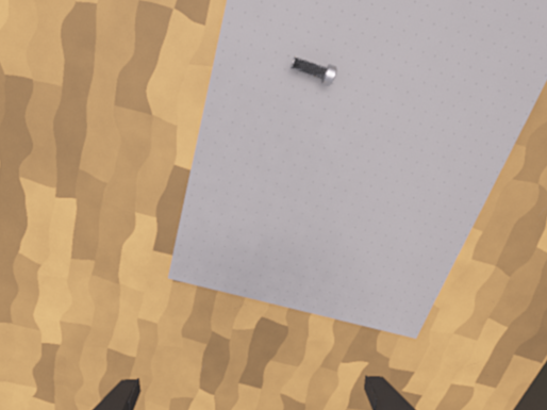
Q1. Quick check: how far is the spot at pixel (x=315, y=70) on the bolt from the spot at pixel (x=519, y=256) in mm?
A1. About 265 millimetres

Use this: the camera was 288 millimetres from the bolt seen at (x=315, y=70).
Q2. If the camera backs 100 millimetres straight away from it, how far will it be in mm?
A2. 388 millimetres

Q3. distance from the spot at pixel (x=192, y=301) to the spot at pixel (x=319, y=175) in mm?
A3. About 180 millimetres

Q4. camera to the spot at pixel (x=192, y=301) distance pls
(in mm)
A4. About 358 millimetres

